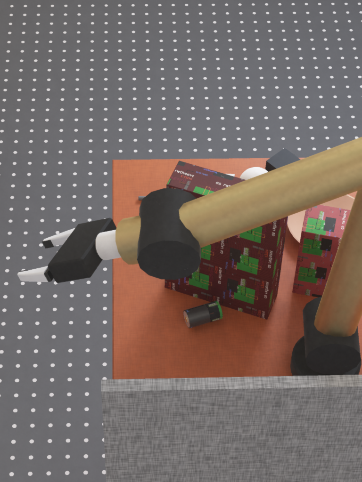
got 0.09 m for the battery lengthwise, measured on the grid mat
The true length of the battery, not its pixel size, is 0.09 m.
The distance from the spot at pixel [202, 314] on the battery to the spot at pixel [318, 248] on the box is 0.32 m.
